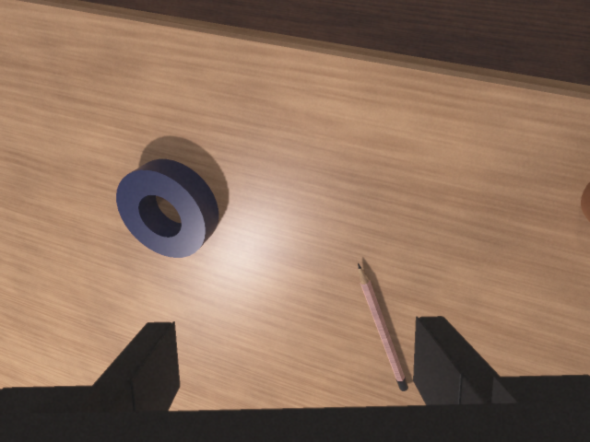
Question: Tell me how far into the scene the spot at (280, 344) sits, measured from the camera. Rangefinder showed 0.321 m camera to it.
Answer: 0.321 m

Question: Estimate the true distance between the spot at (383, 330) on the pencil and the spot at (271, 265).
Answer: Roughly 0.095 m

